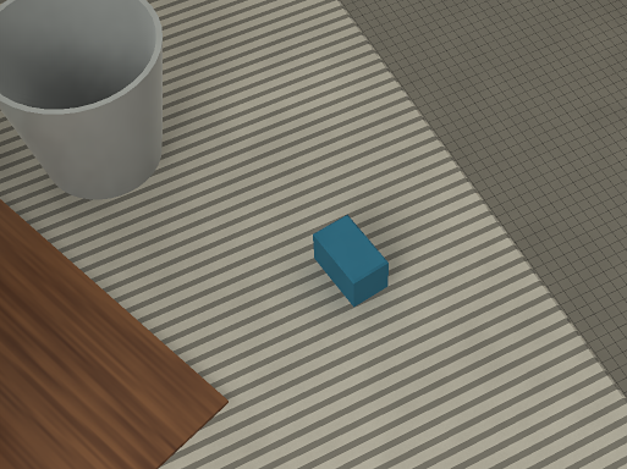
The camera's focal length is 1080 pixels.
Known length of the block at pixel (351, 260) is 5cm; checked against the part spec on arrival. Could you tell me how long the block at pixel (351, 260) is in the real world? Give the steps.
True size ≈ 5.0 cm (as stated)
No estimate is needed, so the answer is 5.0 cm.
